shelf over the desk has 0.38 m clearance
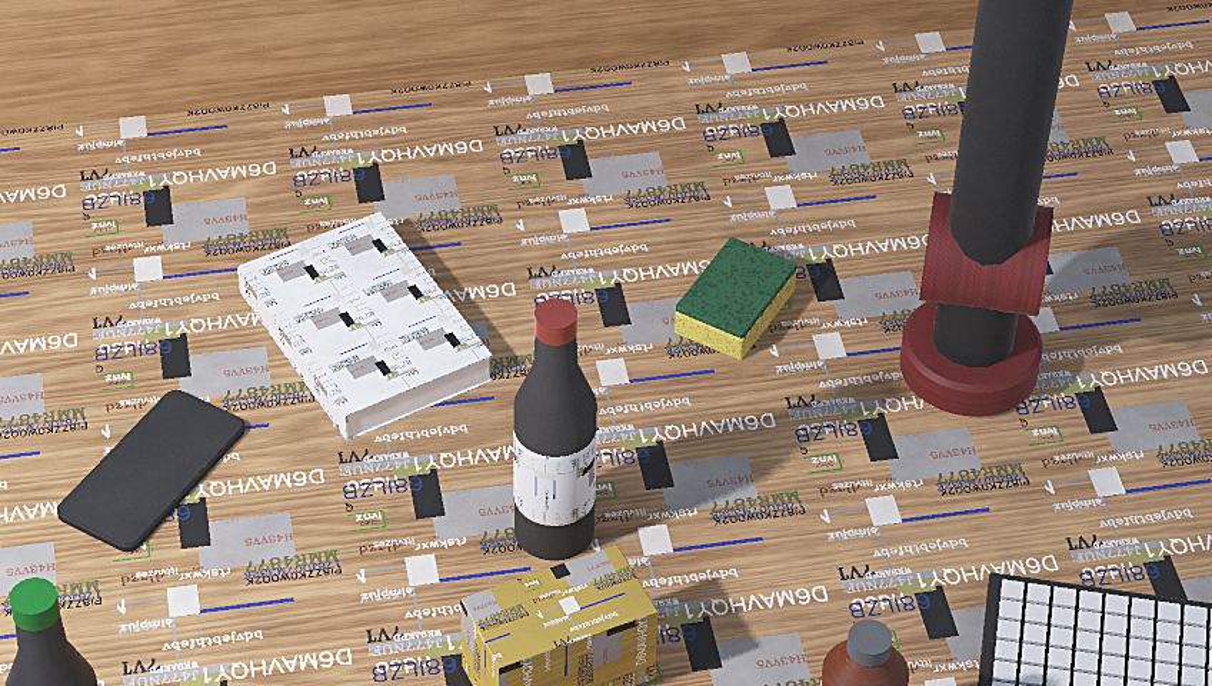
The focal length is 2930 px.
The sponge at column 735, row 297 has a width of 0.07 m.
